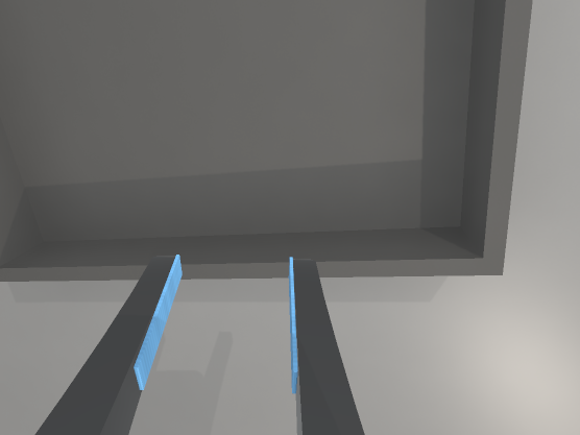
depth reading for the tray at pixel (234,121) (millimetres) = 177
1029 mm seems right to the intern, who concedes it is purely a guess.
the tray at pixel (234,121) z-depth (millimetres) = 177
